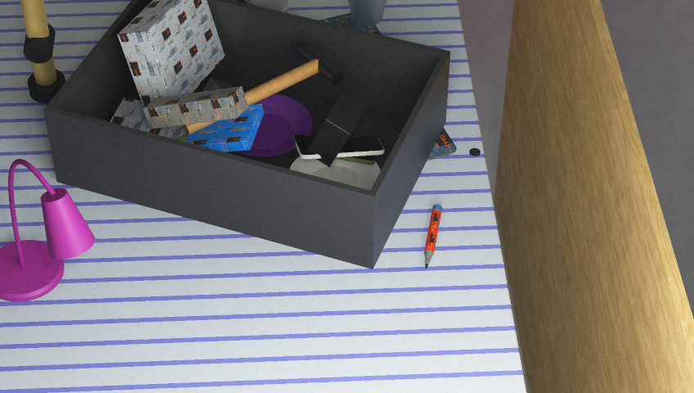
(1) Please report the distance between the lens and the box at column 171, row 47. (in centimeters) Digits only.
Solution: 259
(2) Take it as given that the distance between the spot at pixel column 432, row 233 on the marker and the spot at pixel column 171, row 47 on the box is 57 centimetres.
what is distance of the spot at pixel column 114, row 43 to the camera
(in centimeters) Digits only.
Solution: 264
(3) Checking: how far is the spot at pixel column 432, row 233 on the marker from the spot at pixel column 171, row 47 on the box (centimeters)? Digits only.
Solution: 57
